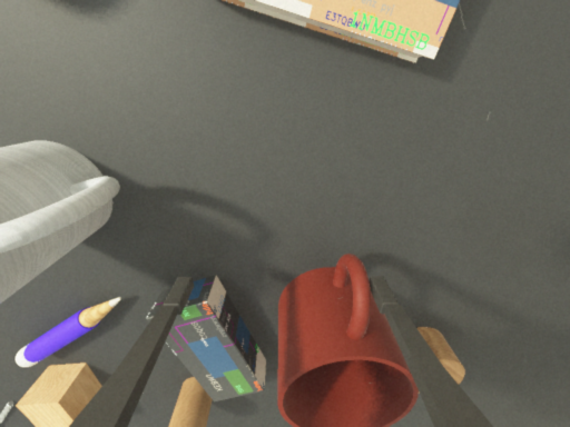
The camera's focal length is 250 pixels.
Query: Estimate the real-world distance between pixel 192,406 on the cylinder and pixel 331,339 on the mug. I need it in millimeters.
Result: Roughly 186 mm
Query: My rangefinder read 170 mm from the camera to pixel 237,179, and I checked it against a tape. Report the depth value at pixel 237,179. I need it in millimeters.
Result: 170 mm
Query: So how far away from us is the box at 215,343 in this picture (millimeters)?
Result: Roughly 196 mm
